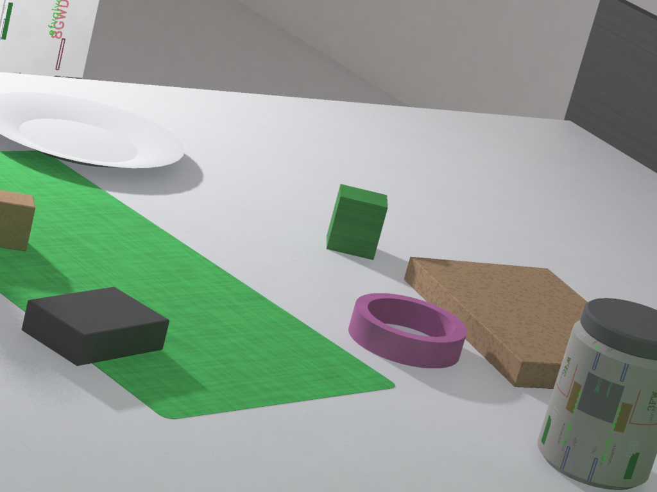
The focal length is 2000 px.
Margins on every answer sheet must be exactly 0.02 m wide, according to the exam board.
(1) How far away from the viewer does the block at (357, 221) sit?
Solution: 1.86 m.
